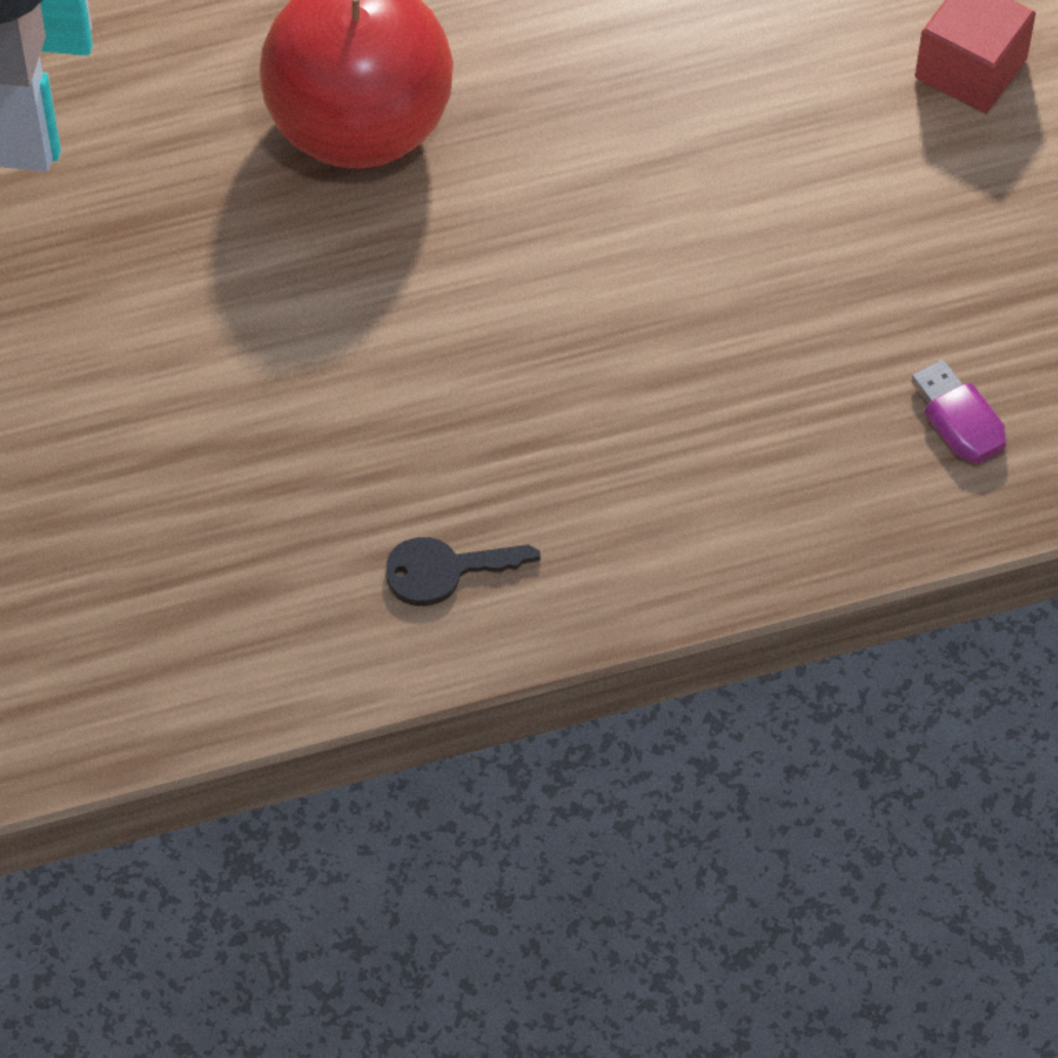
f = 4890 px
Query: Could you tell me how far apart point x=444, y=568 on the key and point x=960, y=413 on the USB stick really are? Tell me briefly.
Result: It's about 0.17 metres.
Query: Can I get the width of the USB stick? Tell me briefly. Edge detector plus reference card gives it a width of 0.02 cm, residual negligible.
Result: About 0.02 metres, going by the photo. Is 0.02 cm a typo?
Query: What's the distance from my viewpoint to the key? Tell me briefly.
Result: I'd say 1.51 metres.
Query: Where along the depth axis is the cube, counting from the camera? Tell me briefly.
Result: It's roughly 1.58 metres from the lens.
